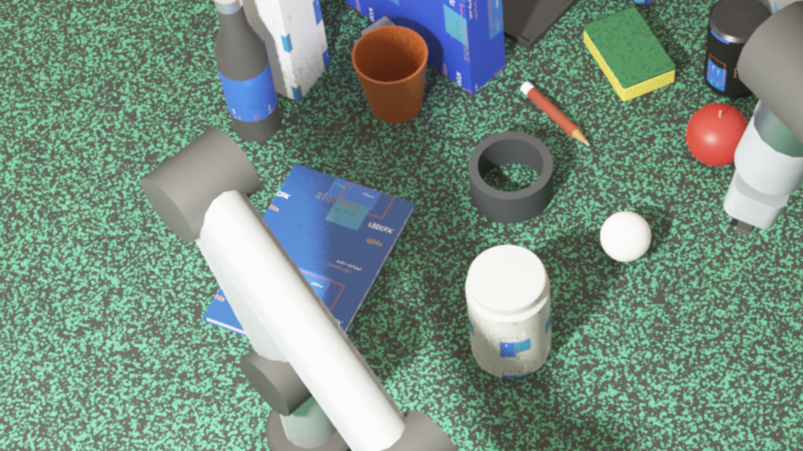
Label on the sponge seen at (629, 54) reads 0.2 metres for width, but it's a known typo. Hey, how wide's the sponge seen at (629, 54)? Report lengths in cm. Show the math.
Depth ≈ 215.8 cm
Endpoints: (602, 70), (654, 36)
Apparent size = √((654 - 602)² + (70 - 36)²) = 62 px
Focal length ≈ 1770 px
Physical size = depth × apparent size / focal length = 215.8 × 62 / 1770 = 7.6 cm
